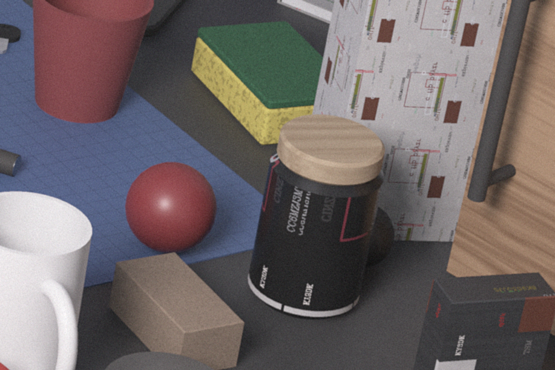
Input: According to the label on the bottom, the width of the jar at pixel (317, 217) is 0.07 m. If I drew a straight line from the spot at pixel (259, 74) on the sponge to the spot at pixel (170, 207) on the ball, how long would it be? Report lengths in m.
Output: 0.23
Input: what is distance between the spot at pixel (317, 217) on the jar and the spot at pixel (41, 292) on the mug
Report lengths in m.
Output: 0.22
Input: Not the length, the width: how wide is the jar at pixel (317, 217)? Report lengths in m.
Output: 0.07
